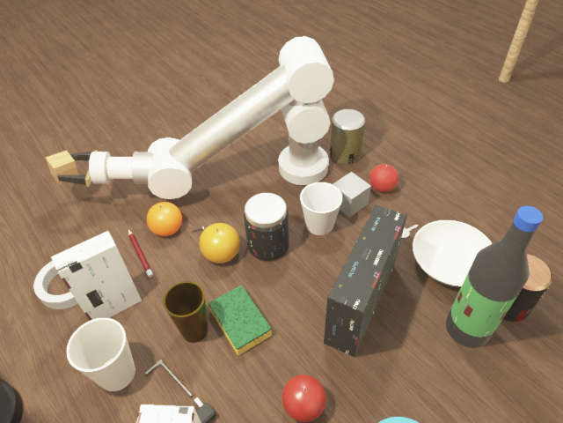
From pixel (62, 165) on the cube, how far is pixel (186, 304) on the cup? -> approximately 39.3 centimetres
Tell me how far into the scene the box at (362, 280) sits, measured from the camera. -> approximately 72.8 centimetres
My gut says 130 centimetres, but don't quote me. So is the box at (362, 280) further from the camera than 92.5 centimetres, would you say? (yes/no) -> no
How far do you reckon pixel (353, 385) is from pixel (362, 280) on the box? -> approximately 18.3 centimetres
